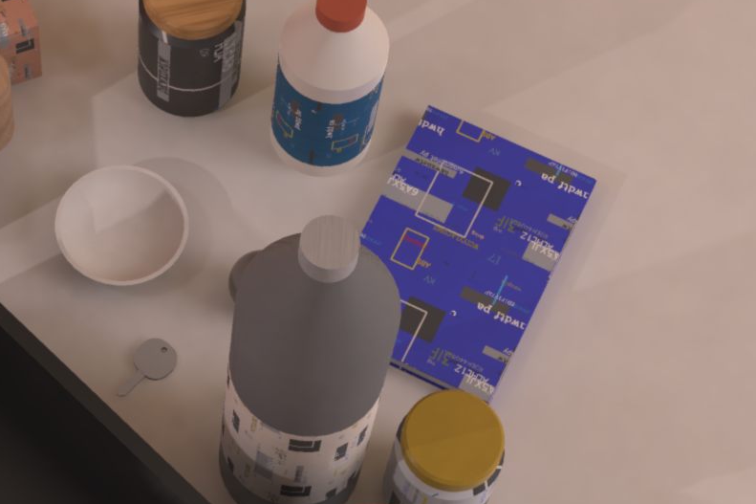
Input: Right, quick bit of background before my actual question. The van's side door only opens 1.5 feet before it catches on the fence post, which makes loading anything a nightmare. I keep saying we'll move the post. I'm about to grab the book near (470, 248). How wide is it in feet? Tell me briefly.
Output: In reality, the book near (470, 248) is 0.4 feet wide.
